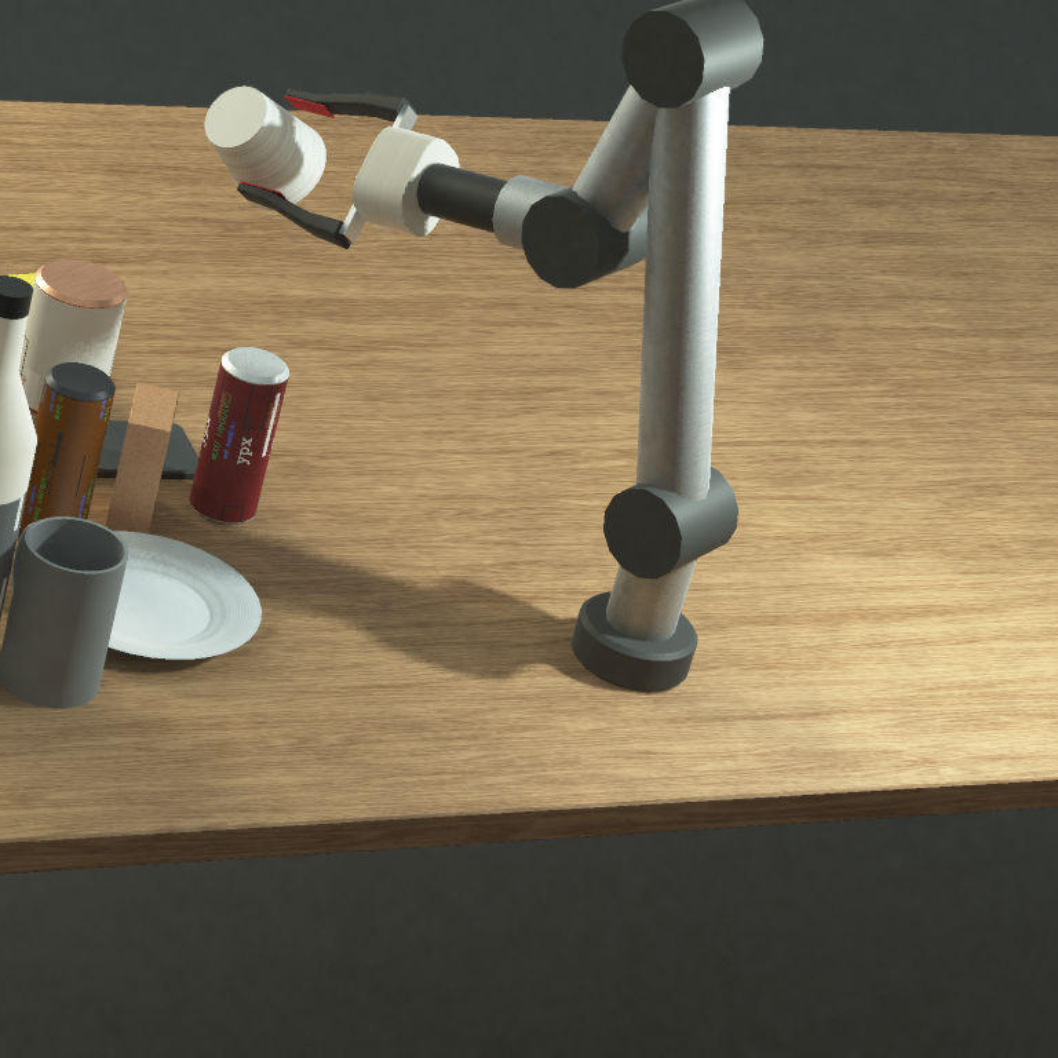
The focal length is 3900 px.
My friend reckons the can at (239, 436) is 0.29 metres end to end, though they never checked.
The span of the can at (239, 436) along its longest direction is 0.14 metres.
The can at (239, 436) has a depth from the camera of 2.98 metres.
